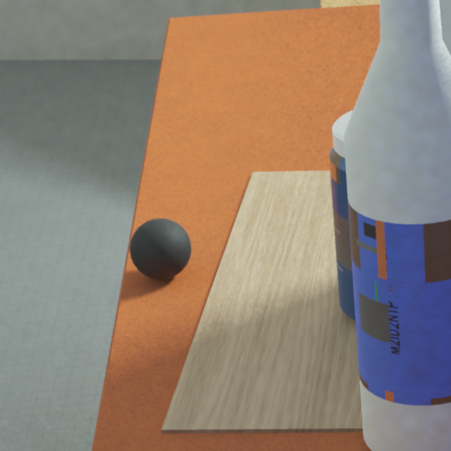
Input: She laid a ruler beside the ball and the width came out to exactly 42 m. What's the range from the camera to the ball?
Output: 1106 mm
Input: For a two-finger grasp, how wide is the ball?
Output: I think there's been a mix-up: it looks like 42 mm, not 42 m.
